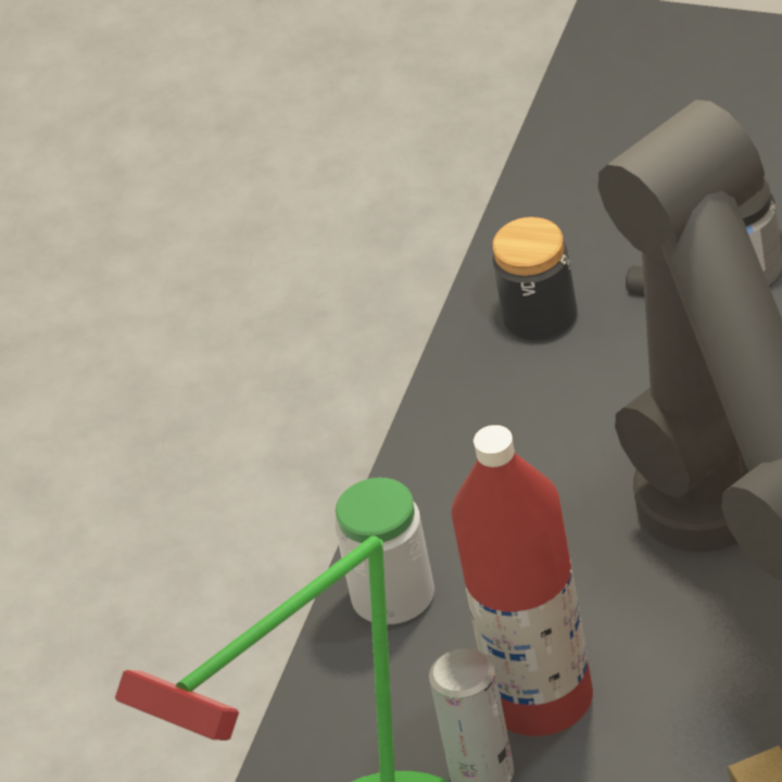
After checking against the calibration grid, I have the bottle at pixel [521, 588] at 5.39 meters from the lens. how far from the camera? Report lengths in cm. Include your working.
Distance from the camera ≈ 539.0 cm (from the question)
So the depth is 539.0 cm.
